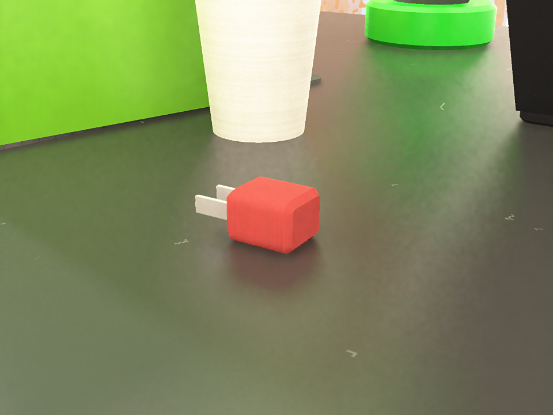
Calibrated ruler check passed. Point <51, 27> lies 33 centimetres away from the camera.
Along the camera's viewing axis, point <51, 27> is 33 centimetres out.
